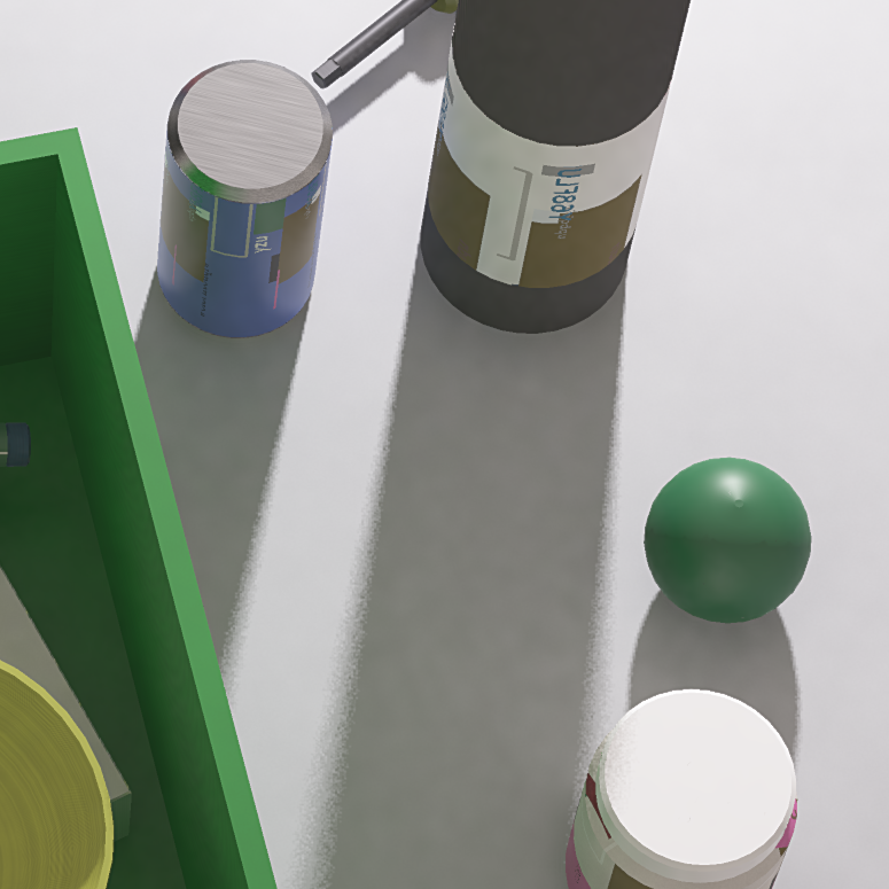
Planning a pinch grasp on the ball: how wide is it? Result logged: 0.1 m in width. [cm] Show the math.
Physical span ≈ 10.0 cm (your figure)
There's nothing to calculate: the width is 10.0 cm.
